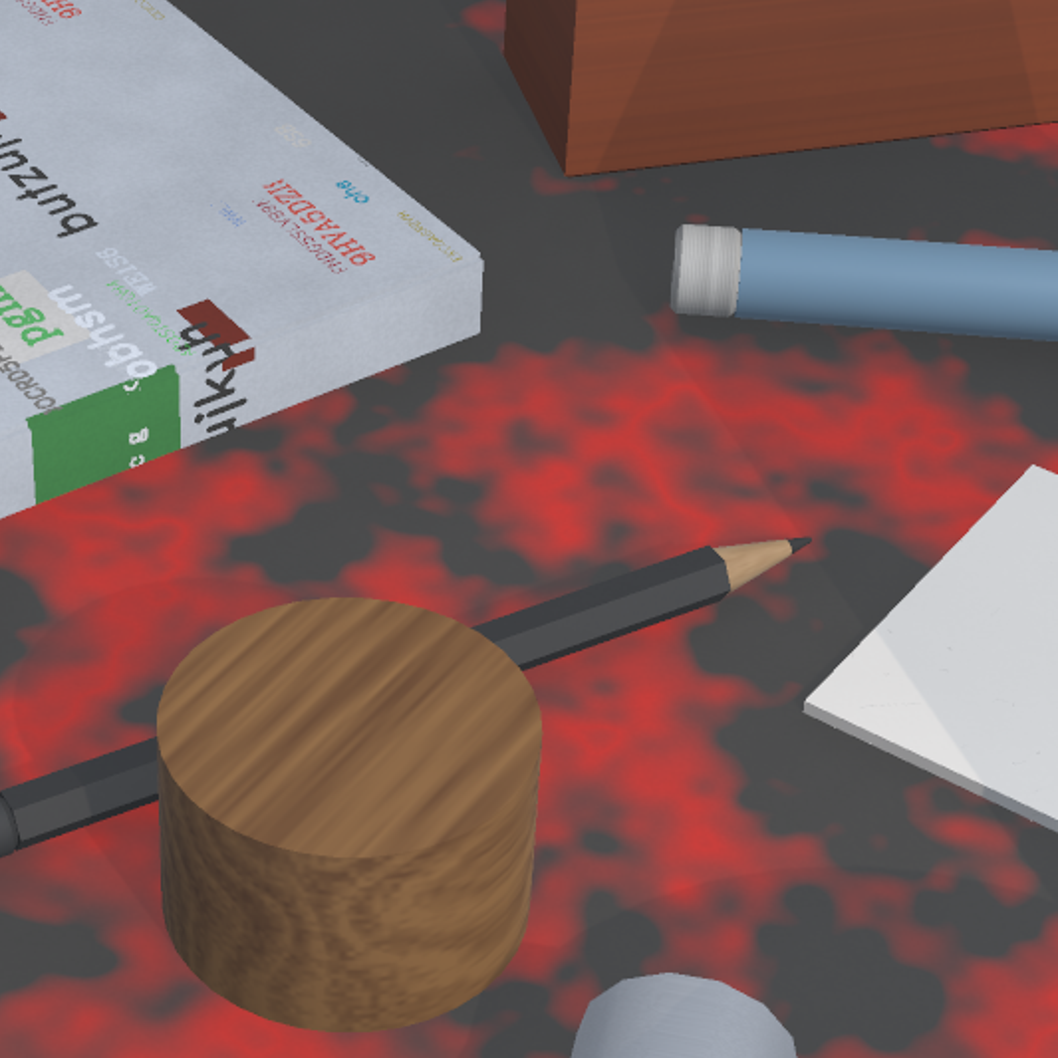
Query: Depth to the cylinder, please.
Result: 39.3 cm.
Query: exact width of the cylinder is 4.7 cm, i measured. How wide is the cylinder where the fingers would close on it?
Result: 4.7 cm.
